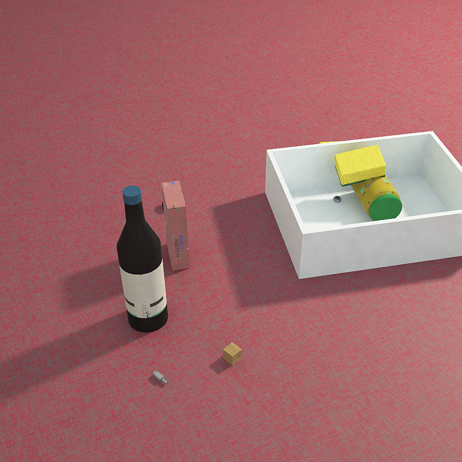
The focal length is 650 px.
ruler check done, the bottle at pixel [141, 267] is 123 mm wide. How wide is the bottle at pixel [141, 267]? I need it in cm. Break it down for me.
True size ≈ 12.3 cm, as given
There's nothing to calculate: the width is 12.3 cm.
